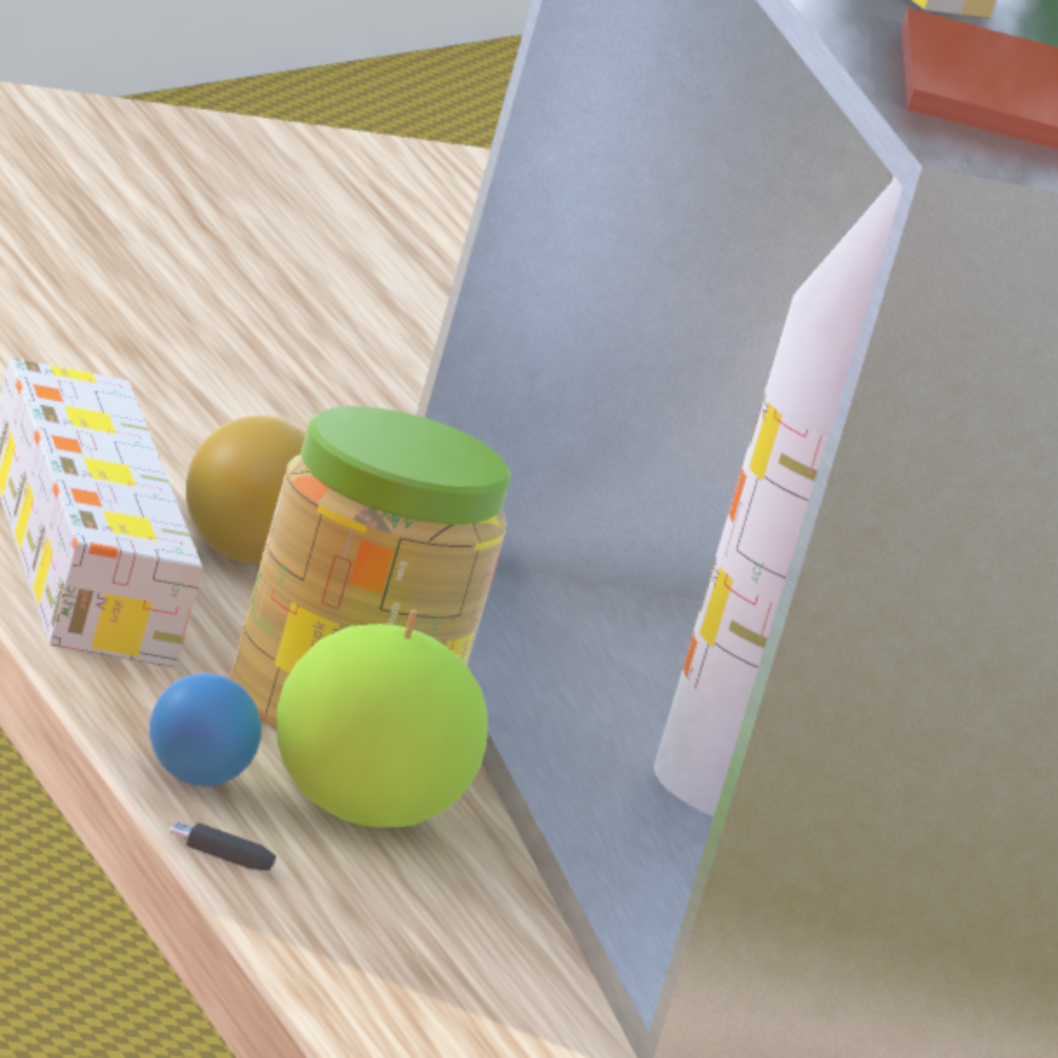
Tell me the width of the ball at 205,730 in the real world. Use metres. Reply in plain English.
I'd say 0.04 m.

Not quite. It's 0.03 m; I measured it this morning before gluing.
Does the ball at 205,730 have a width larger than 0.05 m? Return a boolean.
False

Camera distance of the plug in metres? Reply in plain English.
The camera is 2.03 m from the plug.

